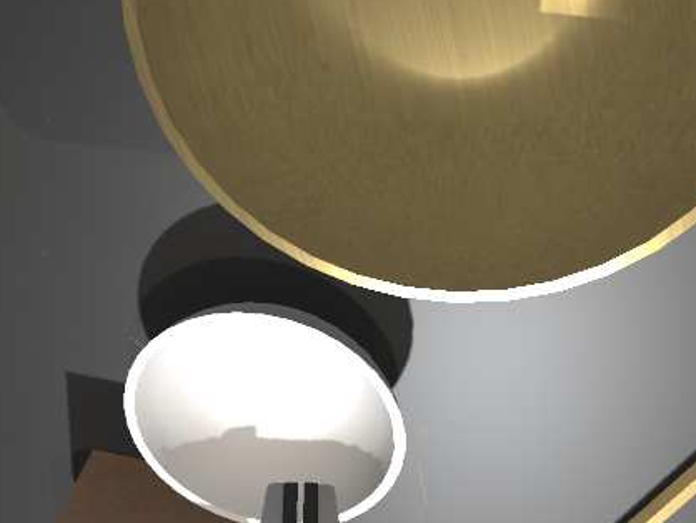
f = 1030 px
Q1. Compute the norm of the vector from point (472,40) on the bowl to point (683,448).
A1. 14 cm

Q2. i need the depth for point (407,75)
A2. 24.7 cm

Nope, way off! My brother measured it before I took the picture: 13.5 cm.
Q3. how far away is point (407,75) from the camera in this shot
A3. 13.5 cm

